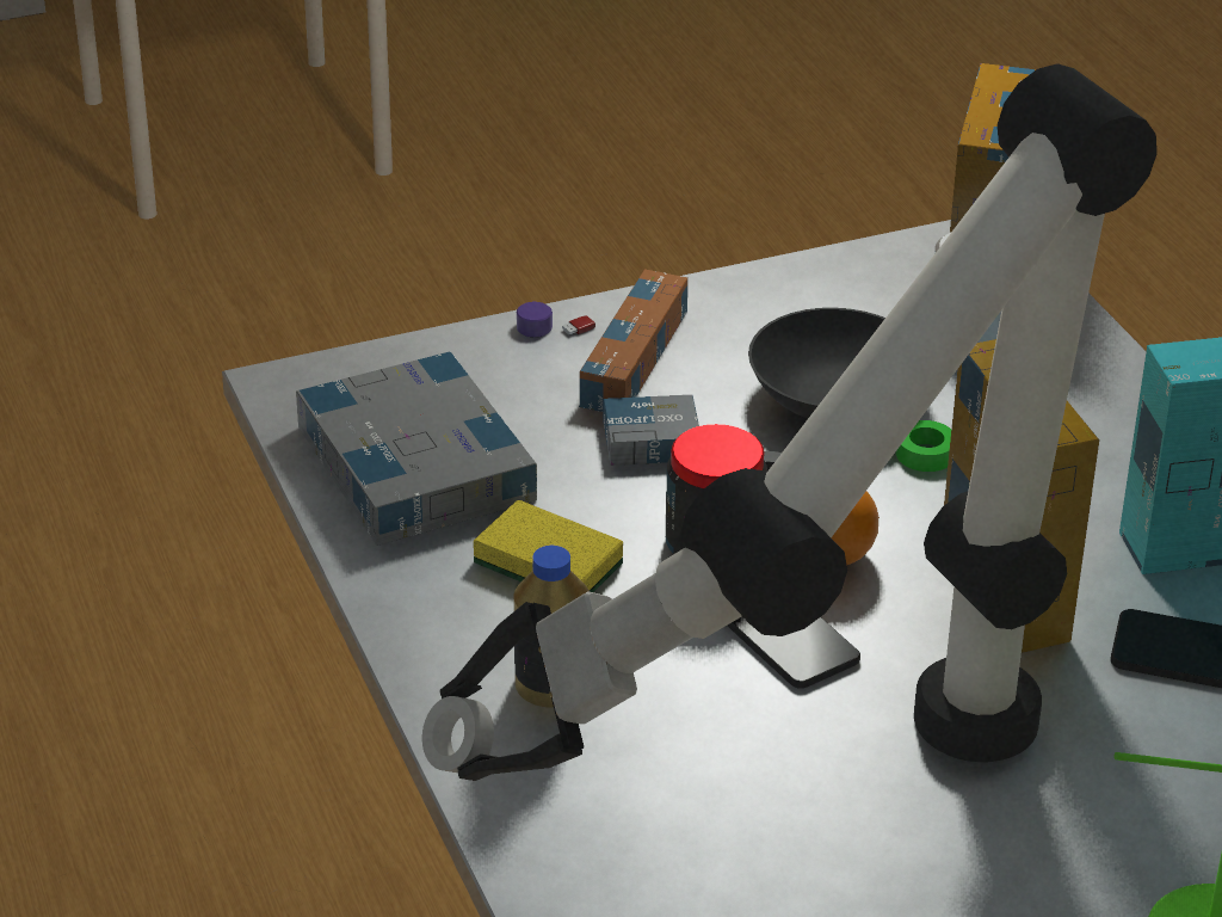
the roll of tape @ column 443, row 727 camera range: 2 m.
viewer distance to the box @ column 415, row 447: 2.5 m.
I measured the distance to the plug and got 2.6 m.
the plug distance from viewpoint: 2.6 m.
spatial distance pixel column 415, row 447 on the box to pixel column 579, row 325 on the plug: 0.3 m.
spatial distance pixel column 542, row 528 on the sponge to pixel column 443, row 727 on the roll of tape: 0.4 m.
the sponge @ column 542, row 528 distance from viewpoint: 2.3 m.
